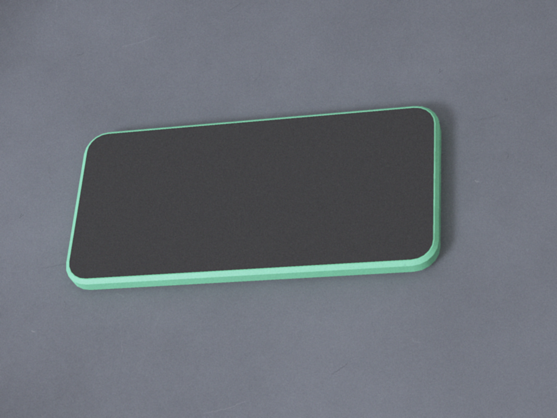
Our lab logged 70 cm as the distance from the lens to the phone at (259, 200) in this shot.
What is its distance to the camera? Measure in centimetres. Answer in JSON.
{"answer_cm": 70}
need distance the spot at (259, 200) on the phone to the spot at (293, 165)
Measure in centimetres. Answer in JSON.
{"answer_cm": 2.6}
